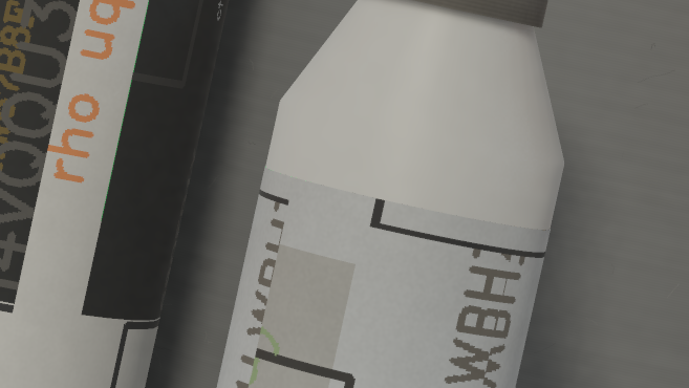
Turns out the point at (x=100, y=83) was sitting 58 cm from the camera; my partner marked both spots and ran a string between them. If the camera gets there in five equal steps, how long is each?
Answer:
It works out to 11.6 cm.
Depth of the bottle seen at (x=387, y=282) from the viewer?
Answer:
The depth is 54.2 cm.
